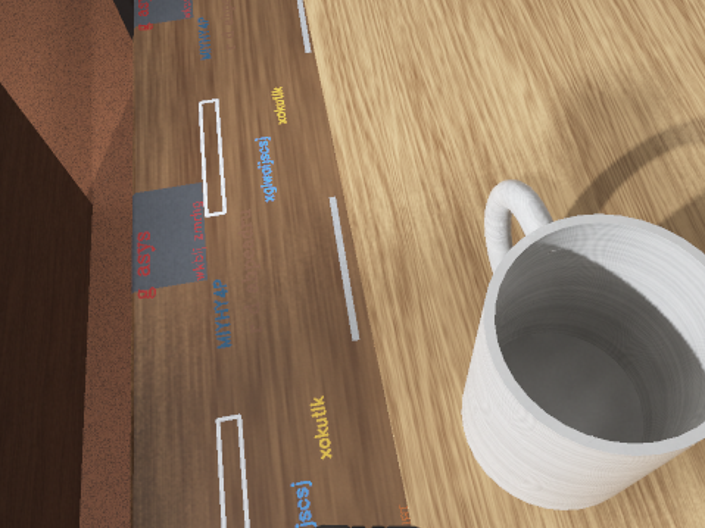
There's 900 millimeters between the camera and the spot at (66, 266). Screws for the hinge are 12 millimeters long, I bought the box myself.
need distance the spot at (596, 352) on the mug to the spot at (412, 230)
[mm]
Straight line: 78 millimeters.
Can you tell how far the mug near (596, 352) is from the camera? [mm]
The depth is 213 millimeters.
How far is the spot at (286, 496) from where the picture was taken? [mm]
It's 203 millimeters away.
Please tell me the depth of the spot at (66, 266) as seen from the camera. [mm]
900 millimeters from the camera.
